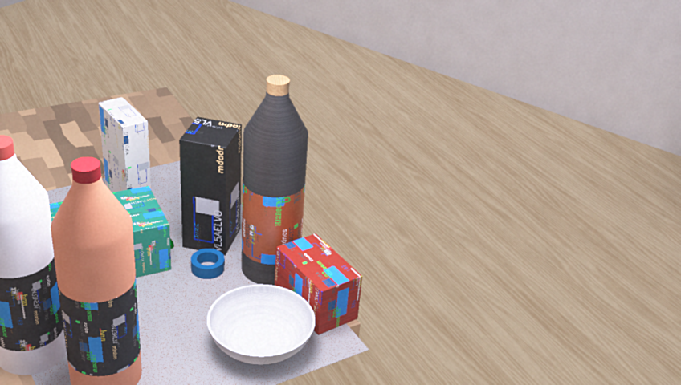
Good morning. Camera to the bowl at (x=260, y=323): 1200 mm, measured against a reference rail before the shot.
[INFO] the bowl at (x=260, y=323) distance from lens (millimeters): 1200
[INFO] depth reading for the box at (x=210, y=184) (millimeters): 1263
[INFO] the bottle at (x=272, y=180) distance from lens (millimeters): 1177
